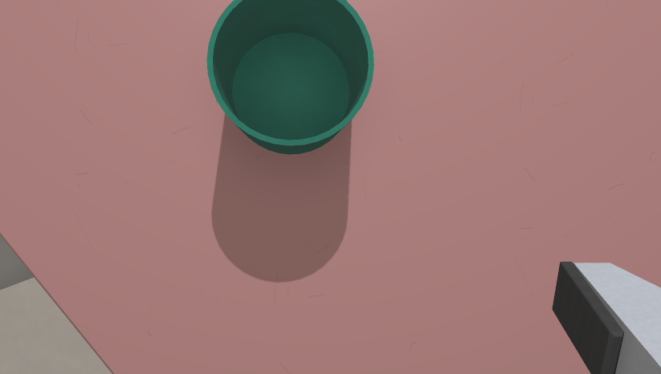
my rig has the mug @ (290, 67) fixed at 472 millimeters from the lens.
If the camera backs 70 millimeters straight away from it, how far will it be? 542 millimeters
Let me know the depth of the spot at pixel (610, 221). 493 millimeters
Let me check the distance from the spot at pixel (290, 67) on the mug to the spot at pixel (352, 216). 122 millimeters
